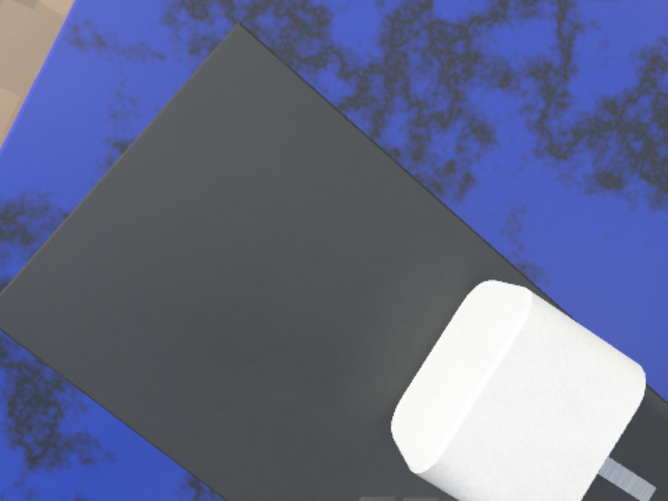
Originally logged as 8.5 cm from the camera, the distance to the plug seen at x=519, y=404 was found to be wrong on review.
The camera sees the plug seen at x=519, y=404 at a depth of 10.2 cm.
